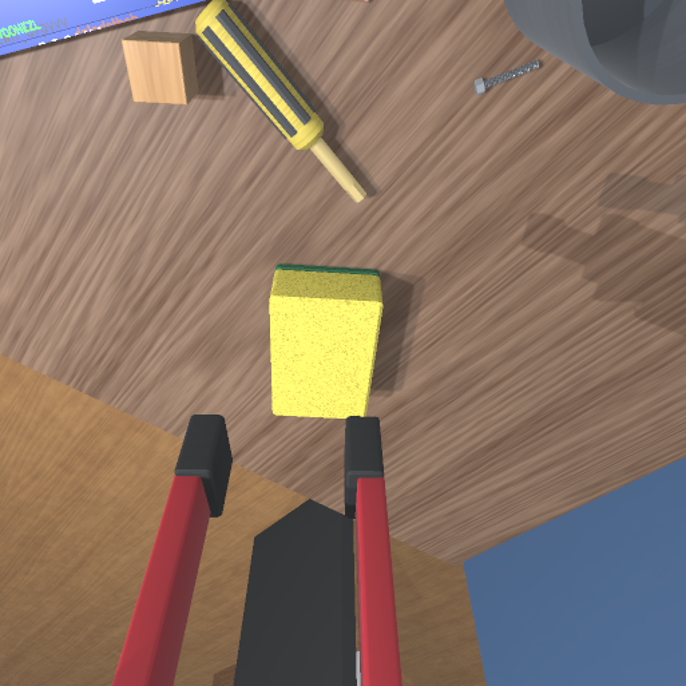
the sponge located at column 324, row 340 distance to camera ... 29.9cm
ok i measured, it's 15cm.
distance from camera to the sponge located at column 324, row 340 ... 15cm
